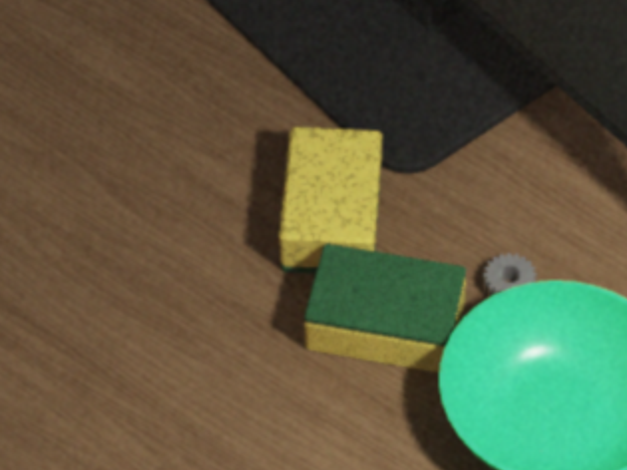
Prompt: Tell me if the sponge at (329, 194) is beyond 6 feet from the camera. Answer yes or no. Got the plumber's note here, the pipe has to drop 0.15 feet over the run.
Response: no

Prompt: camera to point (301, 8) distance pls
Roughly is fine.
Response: 5 feet

